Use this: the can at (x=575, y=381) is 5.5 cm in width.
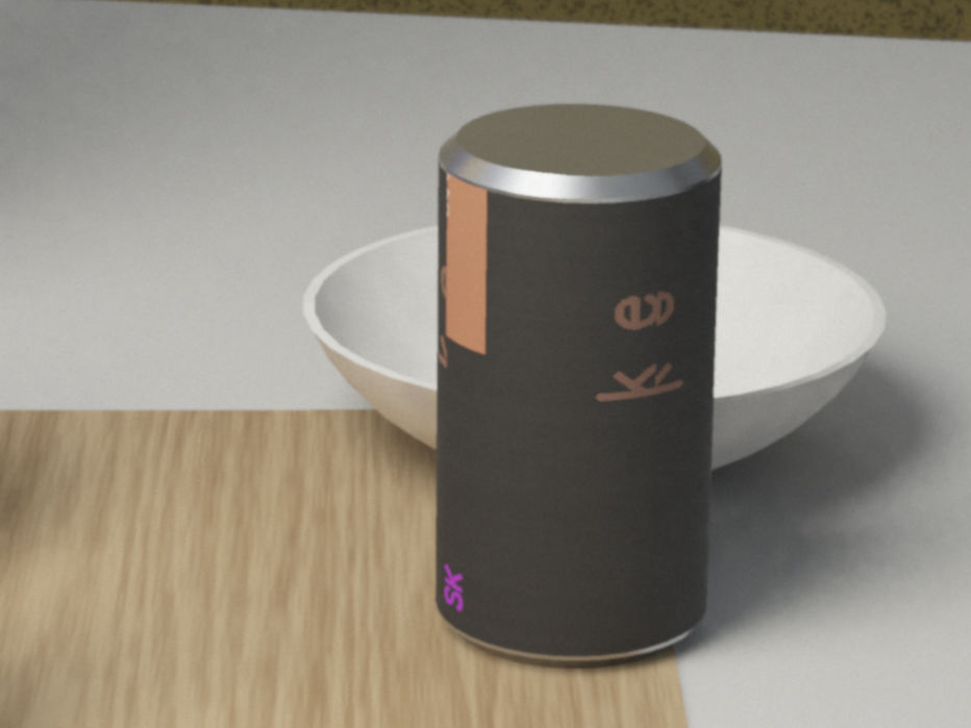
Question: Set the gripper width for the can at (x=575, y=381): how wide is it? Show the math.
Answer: Physical span = 5.5 cm (from the question)
There's nothing to calculate: the width is 5.5 cm.
